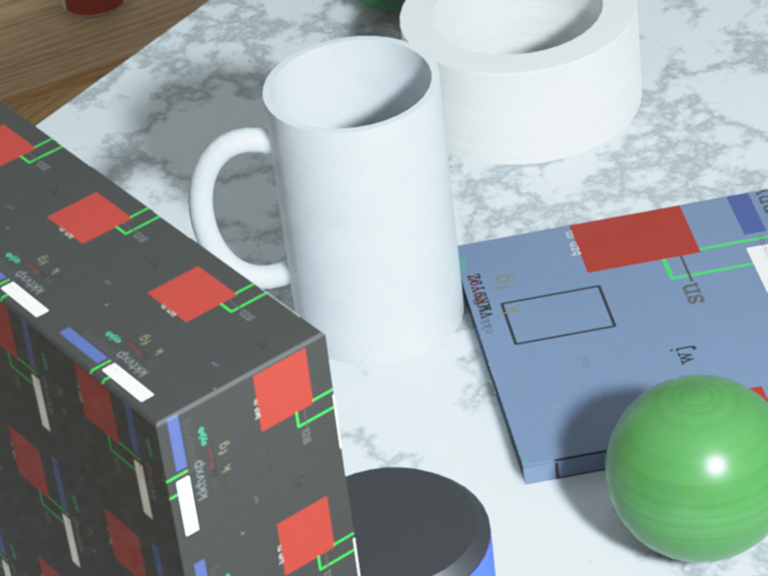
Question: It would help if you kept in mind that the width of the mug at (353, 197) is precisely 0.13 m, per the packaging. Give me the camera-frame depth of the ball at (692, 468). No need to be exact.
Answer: 1.23 m

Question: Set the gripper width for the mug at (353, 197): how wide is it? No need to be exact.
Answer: 0.13 m

